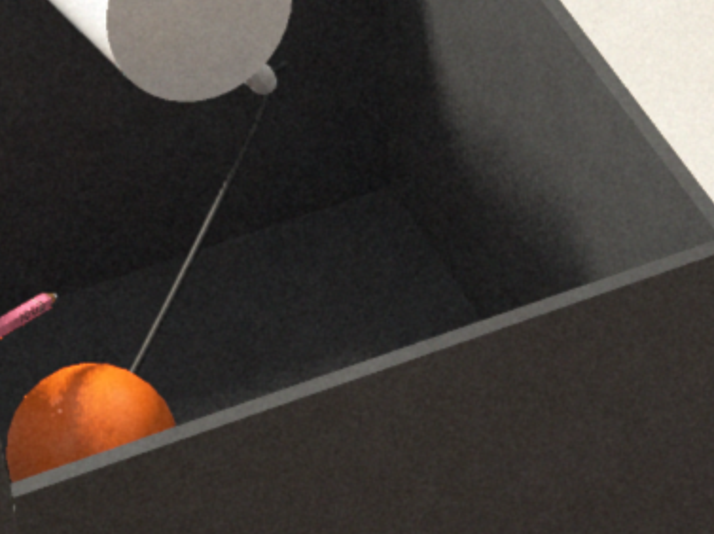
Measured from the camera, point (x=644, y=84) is 2.8 m away.
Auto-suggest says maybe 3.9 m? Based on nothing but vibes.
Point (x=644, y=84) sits 2.8 m from the camera.
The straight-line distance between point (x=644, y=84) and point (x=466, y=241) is 1.1 m.
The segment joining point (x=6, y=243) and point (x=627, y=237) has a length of 0.3 m.
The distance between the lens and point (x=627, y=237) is 1.6 m.
